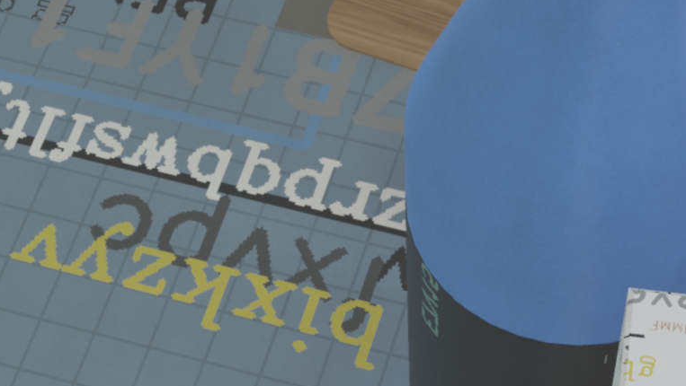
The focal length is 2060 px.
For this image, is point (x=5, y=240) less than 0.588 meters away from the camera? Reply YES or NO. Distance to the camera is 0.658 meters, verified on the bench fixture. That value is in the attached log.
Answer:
NO
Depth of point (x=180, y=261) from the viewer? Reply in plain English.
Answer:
Depth: 0.651 meters.
